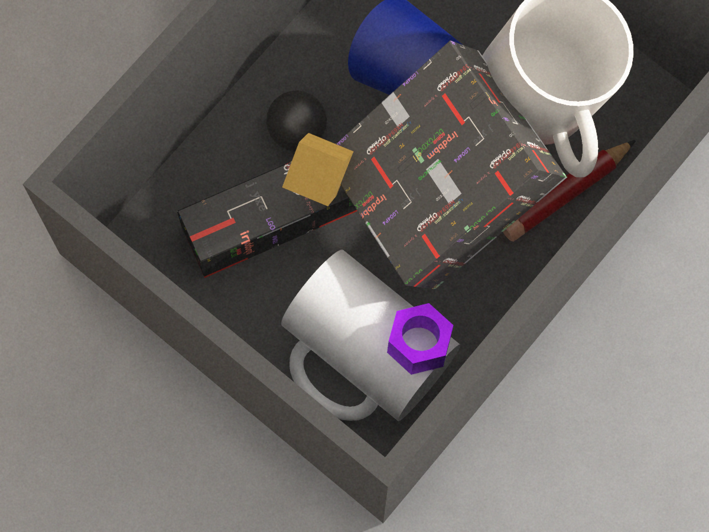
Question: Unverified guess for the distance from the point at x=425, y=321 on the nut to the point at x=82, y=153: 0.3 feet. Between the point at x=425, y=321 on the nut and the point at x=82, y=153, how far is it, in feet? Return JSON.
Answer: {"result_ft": 0.8}

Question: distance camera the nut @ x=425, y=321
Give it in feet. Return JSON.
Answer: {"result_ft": 4.4}

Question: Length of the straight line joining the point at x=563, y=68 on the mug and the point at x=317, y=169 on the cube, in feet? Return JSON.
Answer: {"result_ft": 0.6}

